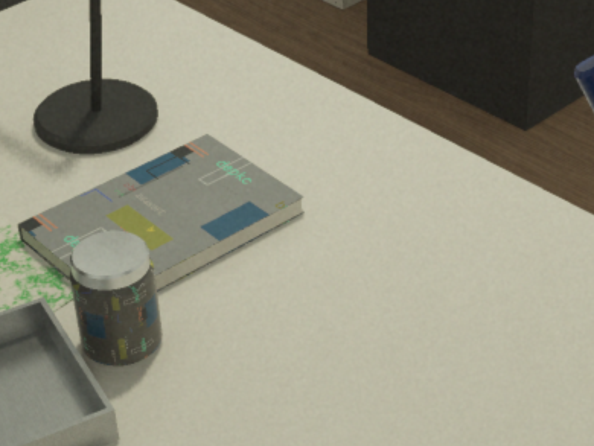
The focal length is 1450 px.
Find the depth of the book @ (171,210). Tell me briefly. The range from the camera to the book @ (171,210) is 134.8 cm.
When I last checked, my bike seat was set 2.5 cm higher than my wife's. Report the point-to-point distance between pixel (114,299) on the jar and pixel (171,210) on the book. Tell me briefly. Pixel (114,299) on the jar and pixel (171,210) on the book are 20.3 cm apart.
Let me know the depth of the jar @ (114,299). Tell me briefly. The camera sees the jar @ (114,299) at a depth of 116.1 cm.
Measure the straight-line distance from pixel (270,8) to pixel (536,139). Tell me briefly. The straight-line distance between pixel (270,8) and pixel (536,139) is 70.5 cm.
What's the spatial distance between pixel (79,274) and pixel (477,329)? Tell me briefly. Pixel (79,274) and pixel (477,329) are 33.7 cm apart.
